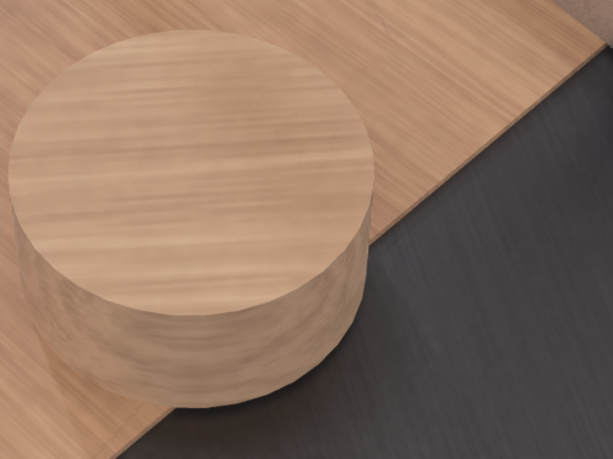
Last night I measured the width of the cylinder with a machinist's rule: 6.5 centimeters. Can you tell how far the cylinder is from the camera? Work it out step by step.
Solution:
Physical size = 6.5 cm, as given
Edge pixels: (13, 219), (370, 219)
Apparent size = 370 - 13 = 357 px
Focal length ≈ 2180 px
Distance = focal length × physical size / apparent size = 2180 × 6.5 / 357 = 39.7 cm
